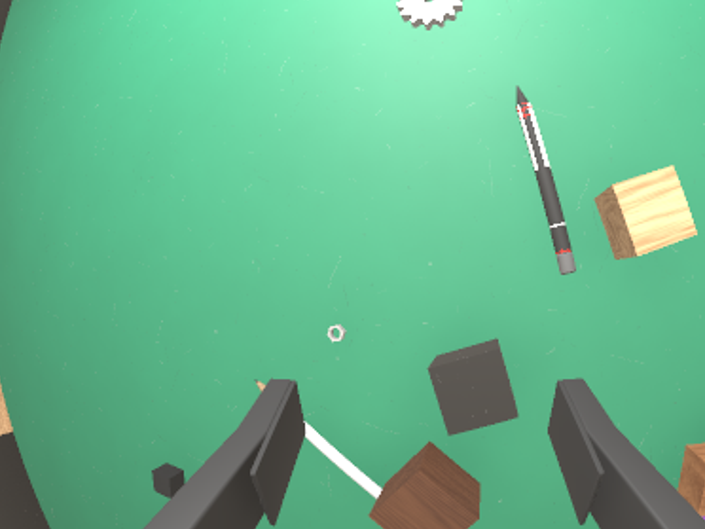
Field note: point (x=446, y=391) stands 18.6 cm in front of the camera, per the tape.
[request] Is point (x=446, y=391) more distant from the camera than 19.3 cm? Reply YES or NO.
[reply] NO.
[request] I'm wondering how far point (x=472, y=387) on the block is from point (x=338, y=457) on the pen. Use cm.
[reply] It comes to 10 cm.
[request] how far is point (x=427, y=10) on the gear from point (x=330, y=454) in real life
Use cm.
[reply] It comes to 27.5 cm.
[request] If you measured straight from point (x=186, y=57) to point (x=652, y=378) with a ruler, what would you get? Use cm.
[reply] It comes to 39 cm.
